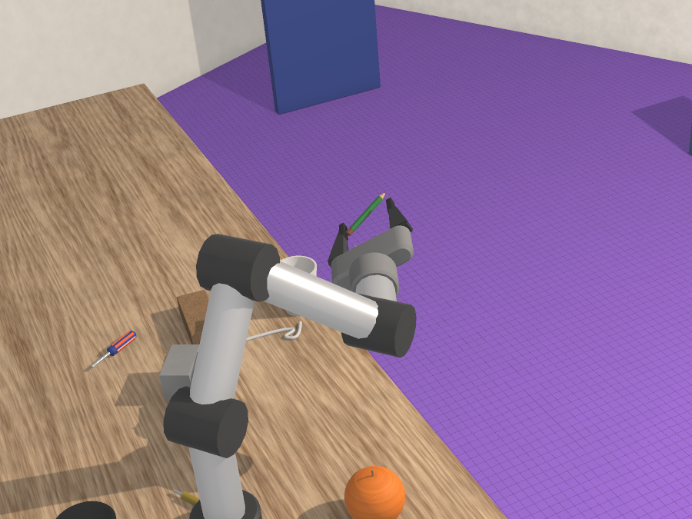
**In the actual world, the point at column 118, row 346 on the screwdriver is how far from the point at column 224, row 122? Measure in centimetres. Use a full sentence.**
The segment joining the point at column 118, row 346 on the screwdriver and the point at column 224, row 122 has a length of 274.6 cm.

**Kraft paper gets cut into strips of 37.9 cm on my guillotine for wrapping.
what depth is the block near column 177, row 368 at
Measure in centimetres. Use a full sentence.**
Relative to the camera, the block near column 177, row 368 sits at a depth of 152.7 cm.

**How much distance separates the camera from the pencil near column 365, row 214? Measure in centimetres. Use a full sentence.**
The z-distance from the camera to the pencil near column 365, row 214 is 152.5 cm.

